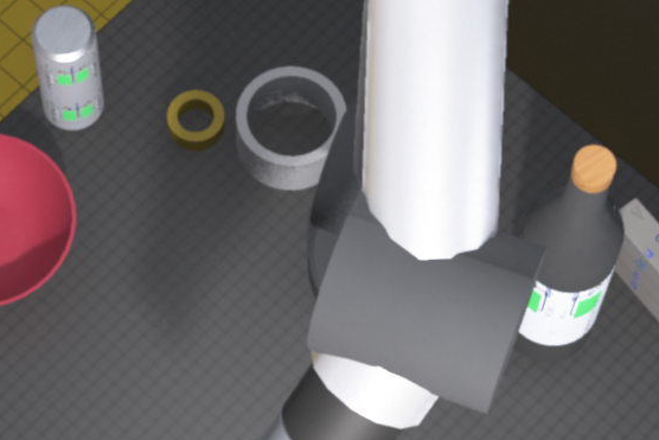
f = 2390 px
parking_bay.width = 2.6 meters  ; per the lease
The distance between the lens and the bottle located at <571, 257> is 1.81 meters.
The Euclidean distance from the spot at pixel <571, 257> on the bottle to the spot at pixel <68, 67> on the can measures 0.45 meters.
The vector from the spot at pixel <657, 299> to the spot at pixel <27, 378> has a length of 0.52 meters.
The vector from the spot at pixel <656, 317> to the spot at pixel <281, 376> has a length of 0.32 meters.
